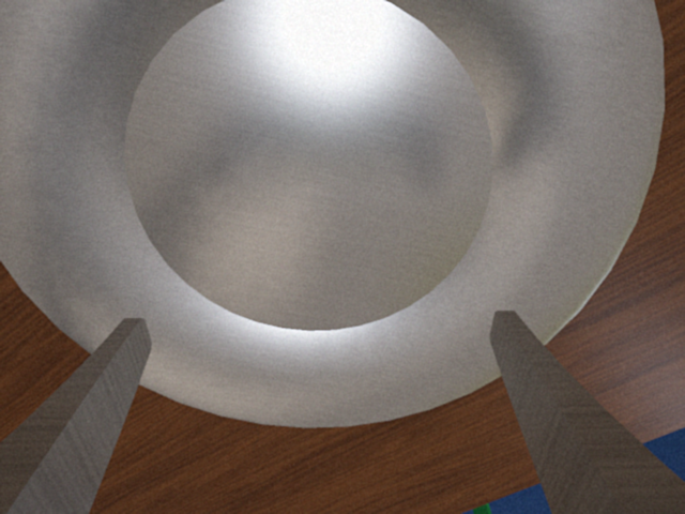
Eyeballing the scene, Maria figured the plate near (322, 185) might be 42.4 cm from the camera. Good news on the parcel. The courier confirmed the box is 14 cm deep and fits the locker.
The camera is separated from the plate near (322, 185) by 17.2 cm.
